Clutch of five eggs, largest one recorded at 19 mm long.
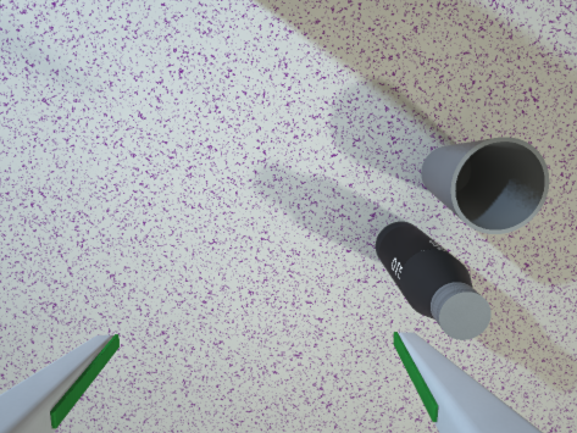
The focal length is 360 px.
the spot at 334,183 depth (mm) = 317
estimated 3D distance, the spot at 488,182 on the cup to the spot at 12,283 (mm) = 429
